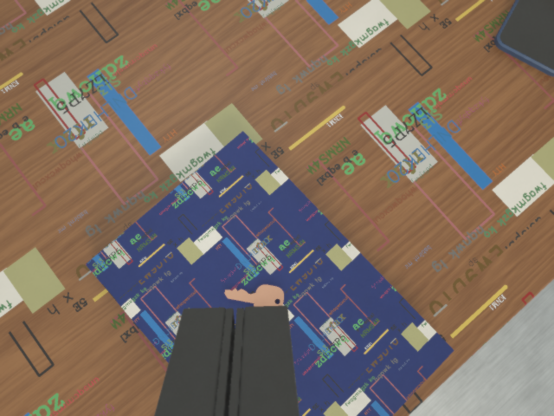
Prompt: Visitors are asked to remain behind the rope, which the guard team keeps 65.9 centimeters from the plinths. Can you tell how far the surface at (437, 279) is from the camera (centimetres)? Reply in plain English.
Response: Roughly 38.8 centimeters from the viewpoint.

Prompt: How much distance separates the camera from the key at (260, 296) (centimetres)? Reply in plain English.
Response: I'd estimate 35.1 centimeters.

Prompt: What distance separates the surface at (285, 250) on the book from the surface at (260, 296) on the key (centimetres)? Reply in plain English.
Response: Looks like 4 centimeters.

